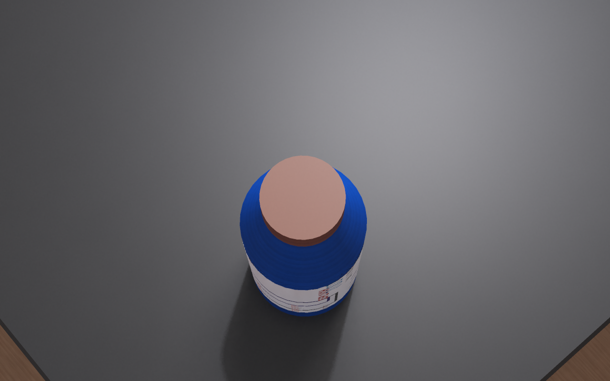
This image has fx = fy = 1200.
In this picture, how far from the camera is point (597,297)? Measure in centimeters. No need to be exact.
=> Maybe 55 cm.
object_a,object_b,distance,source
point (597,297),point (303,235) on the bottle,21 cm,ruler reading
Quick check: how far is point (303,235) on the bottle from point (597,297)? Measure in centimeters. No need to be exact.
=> From what you told me, 21 cm.
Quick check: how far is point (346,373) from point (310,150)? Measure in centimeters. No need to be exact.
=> Straight line: 12 cm.
